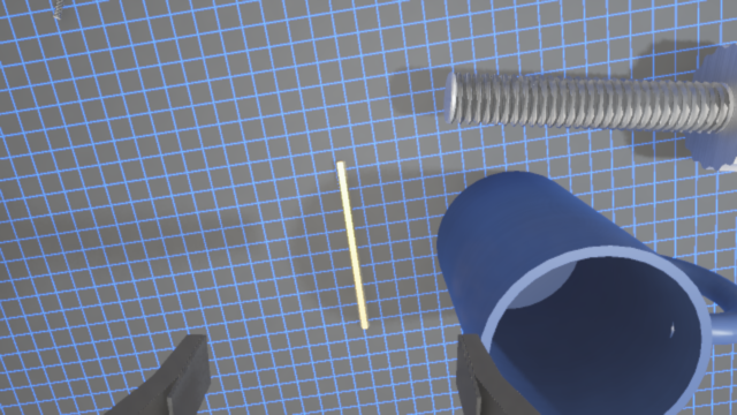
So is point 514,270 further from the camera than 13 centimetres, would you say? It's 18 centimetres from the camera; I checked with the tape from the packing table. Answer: Yes
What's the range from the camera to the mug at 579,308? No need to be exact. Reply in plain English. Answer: The mug at 579,308 is at a depth of 26 centimetres.
